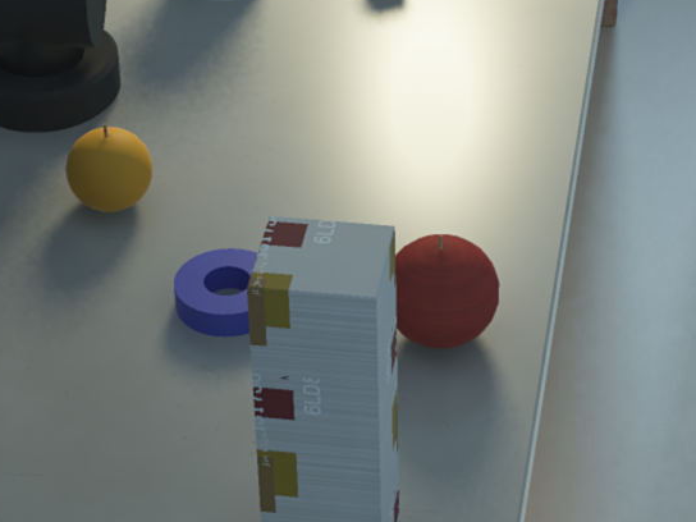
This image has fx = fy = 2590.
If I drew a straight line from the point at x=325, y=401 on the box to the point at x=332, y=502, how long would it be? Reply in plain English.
Around 0.08 m, point to point.
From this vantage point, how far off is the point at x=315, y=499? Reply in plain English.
Roughly 1.48 m from the viewpoint.
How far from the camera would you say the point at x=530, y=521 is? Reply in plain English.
Estimated at 2.93 m.
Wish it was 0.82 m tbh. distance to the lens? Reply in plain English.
Looks like 2.93 m.
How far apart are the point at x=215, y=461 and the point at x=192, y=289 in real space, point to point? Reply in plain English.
approx 0.15 m
